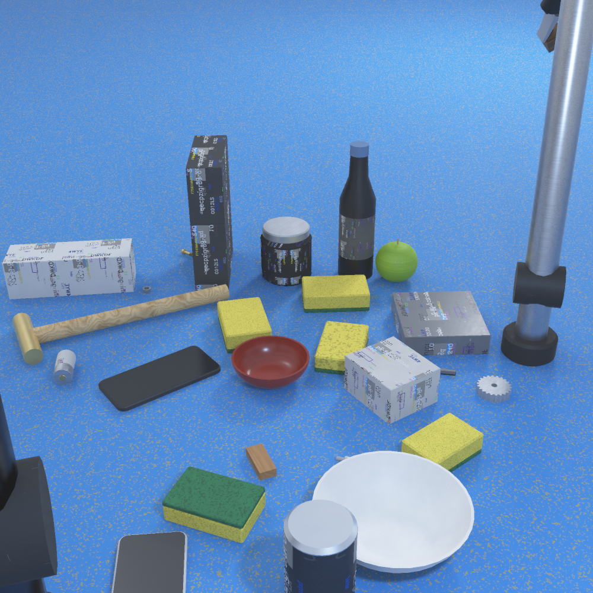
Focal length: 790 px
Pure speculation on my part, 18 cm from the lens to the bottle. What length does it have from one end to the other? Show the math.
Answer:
Depth ≈ 129.1 cm
Opposite edges: (355, 274), (359, 141)
Size in the image = √((359 - 355)² + (274 - 141)²) = 133 px
Actual size = depth × size in the image / focal length = 129.1 × 133 / 790 = 21.7 cm
